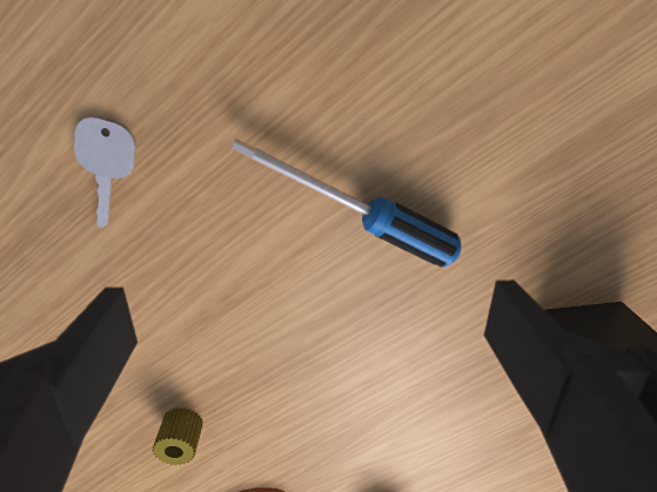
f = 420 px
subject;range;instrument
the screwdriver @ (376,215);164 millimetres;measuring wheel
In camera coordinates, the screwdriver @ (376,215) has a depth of 164 millimetres.
